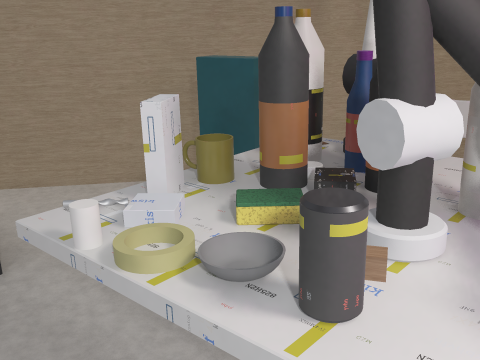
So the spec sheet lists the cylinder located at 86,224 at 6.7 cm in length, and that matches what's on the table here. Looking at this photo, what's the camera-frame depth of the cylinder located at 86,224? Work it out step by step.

Actual size ≈ 6.7 cm (as stated)
Edges: (82, 199), (89, 249)
Apparent size = √((89 − 82)² + (249 − 199)²) = 50 px
Focal length ≈ 500 px
Depth = focal length × actual size / apparent size = 500 × 6.7 / 50 = 67.0 cm
